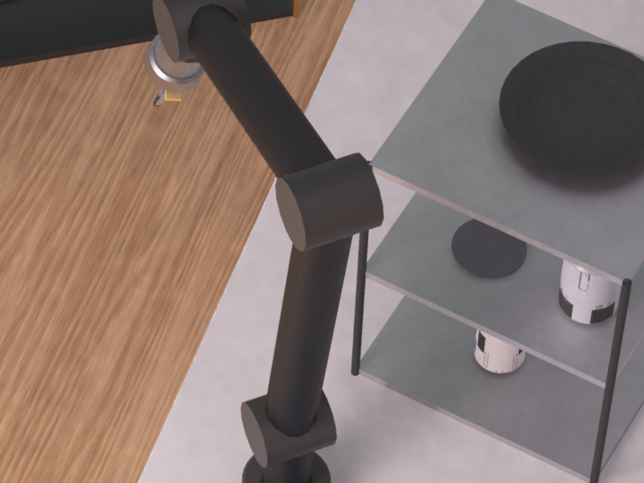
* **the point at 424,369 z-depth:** 14.8 feet
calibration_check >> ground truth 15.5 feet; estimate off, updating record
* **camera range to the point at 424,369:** 15.5 feet
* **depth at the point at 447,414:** 15.4 feet
